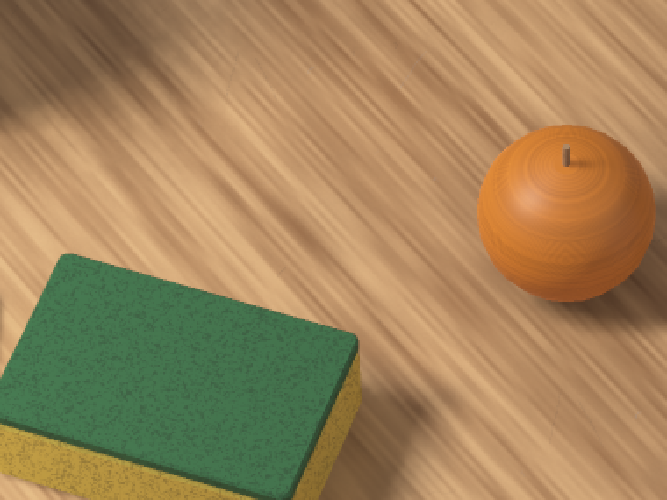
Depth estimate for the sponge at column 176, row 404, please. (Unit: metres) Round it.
Approximately 1.8 m.
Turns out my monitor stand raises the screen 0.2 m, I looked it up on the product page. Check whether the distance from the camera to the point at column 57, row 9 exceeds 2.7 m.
Nope.
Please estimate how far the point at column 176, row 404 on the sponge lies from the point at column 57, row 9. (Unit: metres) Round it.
Approximately 0.2 m.
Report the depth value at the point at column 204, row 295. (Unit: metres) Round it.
Approximately 1.8 m.
